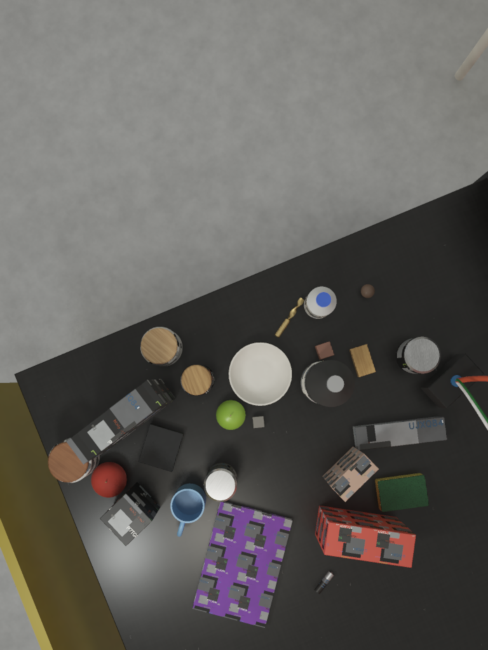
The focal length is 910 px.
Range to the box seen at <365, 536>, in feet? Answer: ~5.6 feet
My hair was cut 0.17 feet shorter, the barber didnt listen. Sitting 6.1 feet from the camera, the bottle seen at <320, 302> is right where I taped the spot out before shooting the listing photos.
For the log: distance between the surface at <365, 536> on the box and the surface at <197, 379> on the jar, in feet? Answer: ~1.5 feet
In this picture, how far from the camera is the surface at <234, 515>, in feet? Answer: ~6.4 feet
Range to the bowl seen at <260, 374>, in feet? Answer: ~6.5 feet
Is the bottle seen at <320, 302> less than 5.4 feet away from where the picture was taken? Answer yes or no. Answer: no
